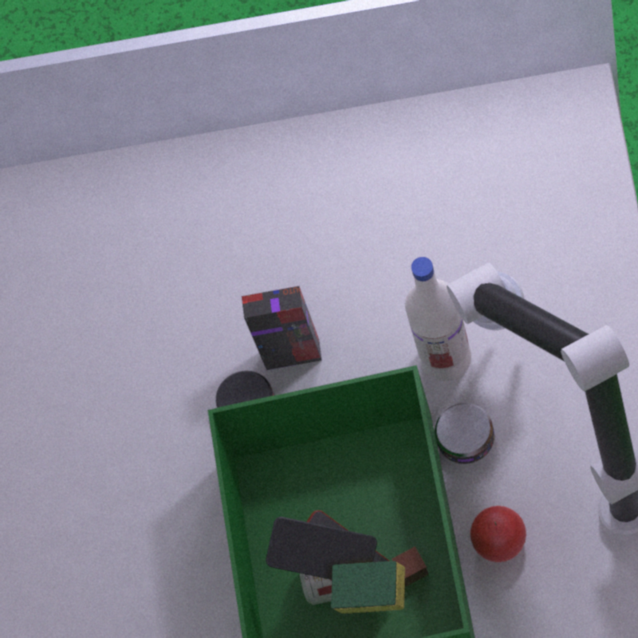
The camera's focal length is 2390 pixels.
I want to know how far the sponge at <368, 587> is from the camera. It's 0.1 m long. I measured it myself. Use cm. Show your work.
Real span = 10.0 cm (given)
Opposite edges: (331, 589), (404, 584)
Apparent span = sqrt((404 - 331)^2 + (589 - 584)^2) = 73 px
Depth = focal length * real span / apparent span = 2390 * 10.0 / 73 = 327.4 cm
